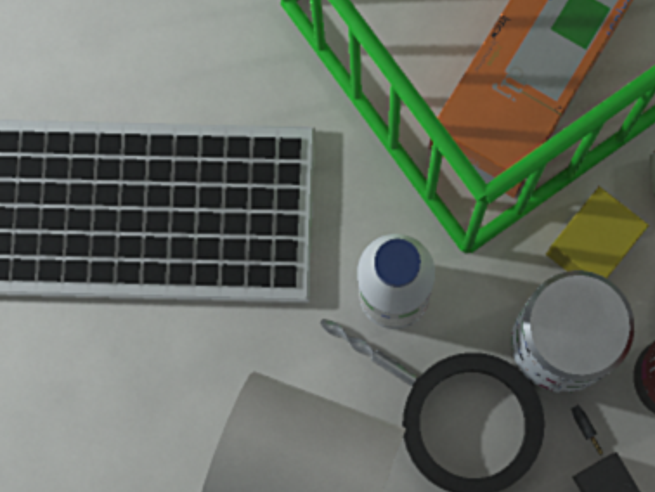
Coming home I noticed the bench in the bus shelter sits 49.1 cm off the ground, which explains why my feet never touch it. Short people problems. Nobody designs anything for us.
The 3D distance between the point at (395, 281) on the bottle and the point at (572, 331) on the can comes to 13 cm.
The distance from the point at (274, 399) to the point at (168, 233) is 44.2 cm.
